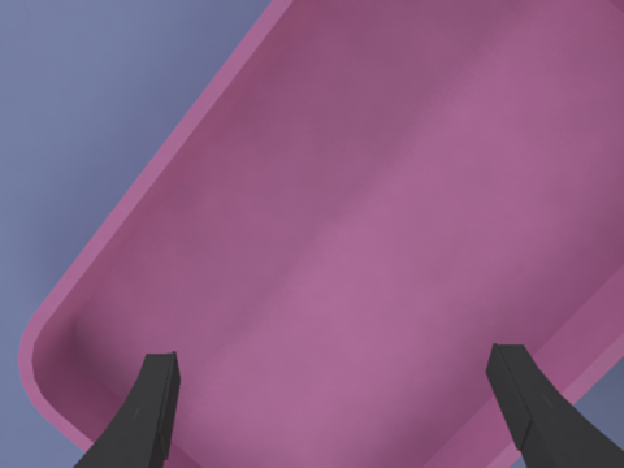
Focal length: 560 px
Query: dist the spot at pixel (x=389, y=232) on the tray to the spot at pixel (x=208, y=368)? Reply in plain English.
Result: Straight-line distance, the spot at pixel (x=389, y=232) on the tray to the spot at pixel (x=208, y=368): 106 mm.
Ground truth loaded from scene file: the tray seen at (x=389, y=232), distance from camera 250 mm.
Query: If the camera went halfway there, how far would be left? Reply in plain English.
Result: Going by the figure you gave, it's 125 mm.
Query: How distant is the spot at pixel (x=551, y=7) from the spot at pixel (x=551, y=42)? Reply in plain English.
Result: The segment joining the spot at pixel (x=551, y=42) and the spot at pixel (x=551, y=7) has a length of 14 mm.
